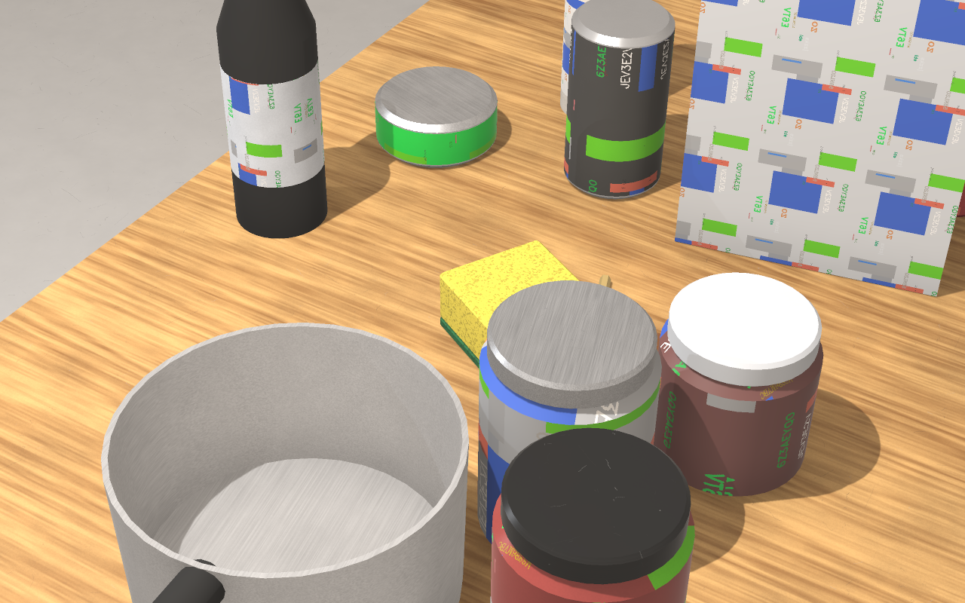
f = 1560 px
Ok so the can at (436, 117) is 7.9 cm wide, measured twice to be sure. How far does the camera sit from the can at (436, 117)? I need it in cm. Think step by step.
Physical size ≈ 7.9 cm (your figure)
Endpoints: (375, 117), (496, 117)
Size in the image = 496 − 375 = 121 px
Depth = focal length × physical size / size in the image = 1560 × 7.9 / 121 = 101.9 cm
